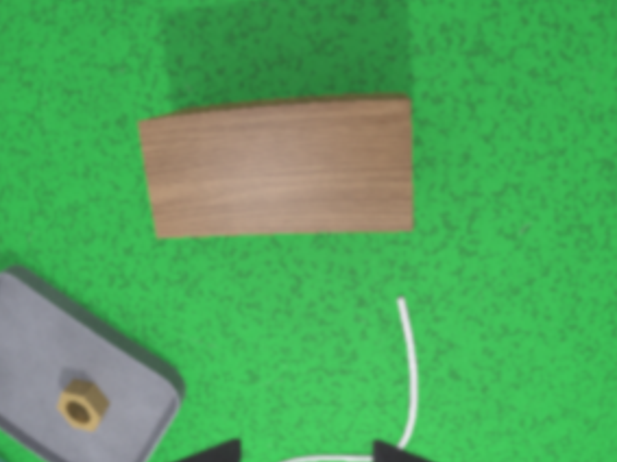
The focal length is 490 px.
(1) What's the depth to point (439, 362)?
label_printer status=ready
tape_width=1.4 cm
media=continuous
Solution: Seen from the camera, point (439, 362) lies at a depth of 31.7 cm.
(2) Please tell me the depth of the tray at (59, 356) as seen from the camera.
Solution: Seen from the camera, the tray at (59, 356) lies at a depth of 36.4 cm.
